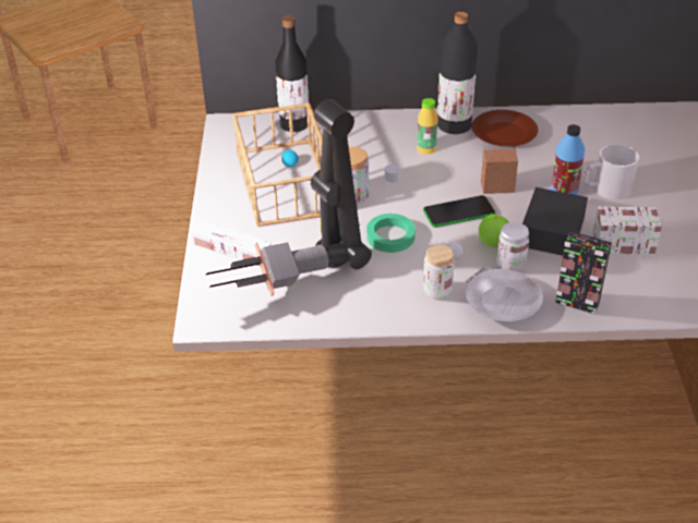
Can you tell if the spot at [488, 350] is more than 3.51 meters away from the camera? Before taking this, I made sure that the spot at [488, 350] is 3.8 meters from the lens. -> yes
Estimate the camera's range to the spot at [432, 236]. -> approx. 2.76 meters
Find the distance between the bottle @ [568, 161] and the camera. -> approx. 2.8 meters
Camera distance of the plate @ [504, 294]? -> approx. 2.58 meters
